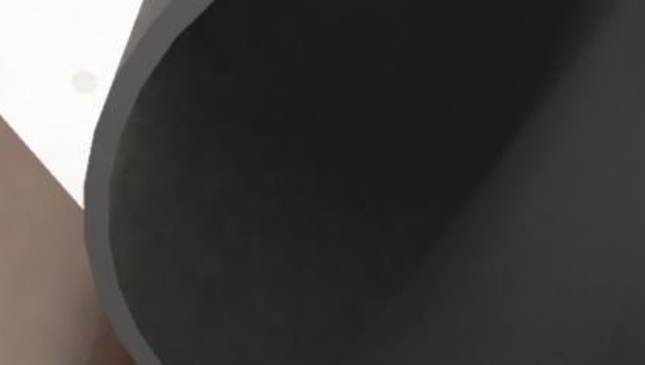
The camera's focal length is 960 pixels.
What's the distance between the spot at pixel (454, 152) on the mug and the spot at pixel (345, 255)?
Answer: about 43 mm
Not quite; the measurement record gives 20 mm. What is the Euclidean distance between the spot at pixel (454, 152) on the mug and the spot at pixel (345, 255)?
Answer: 20 mm
